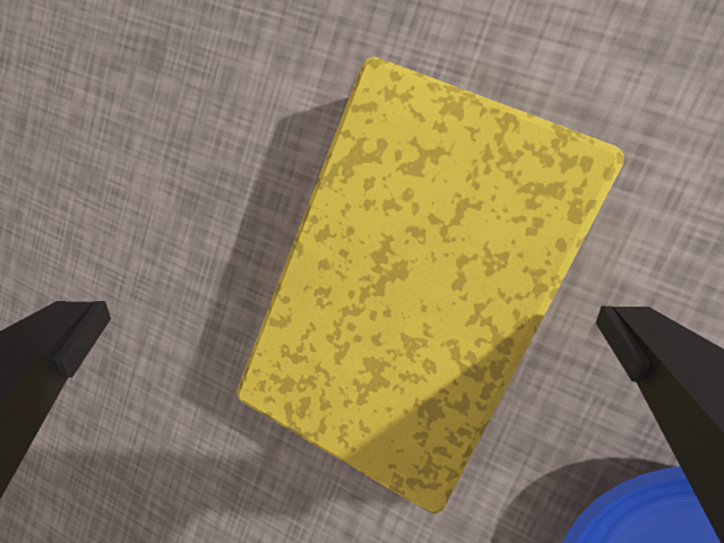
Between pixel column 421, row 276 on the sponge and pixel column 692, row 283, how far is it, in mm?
Approximately 74 mm.
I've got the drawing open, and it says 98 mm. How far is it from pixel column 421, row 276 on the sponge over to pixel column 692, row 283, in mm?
It comes to 98 mm.
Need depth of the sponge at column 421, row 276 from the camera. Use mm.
The camera is 172 mm from the sponge at column 421, row 276.
